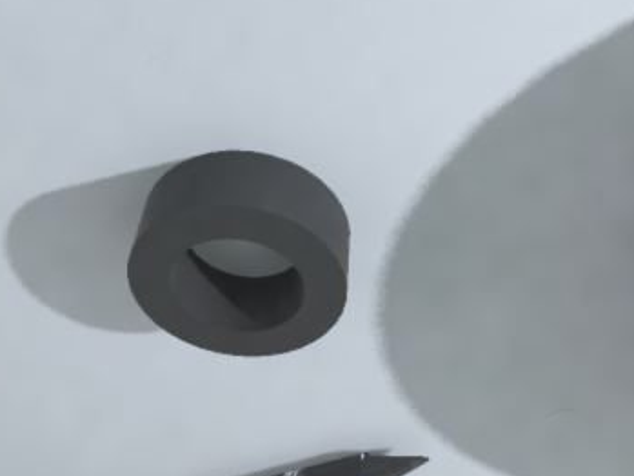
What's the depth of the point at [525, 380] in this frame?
About 240 mm.
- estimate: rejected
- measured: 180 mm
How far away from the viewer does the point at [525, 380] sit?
180 mm.
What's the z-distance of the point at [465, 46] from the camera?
About 125 mm.
